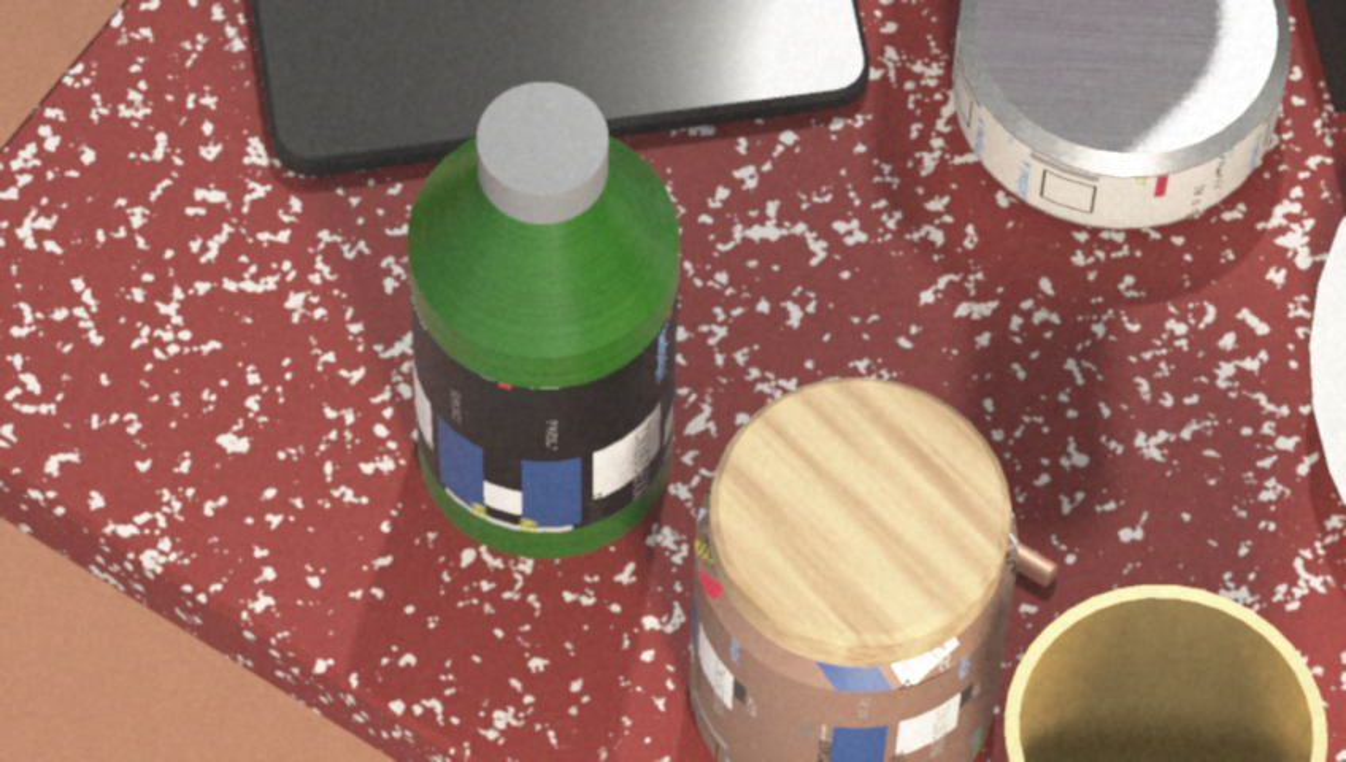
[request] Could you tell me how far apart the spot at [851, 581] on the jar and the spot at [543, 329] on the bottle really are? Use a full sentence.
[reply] Taking depth into account, the spot at [851, 581] on the jar and the spot at [543, 329] on the bottle are 0.09 m apart.
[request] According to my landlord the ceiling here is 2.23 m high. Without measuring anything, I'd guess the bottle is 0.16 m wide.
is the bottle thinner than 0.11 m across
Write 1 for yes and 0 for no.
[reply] 1
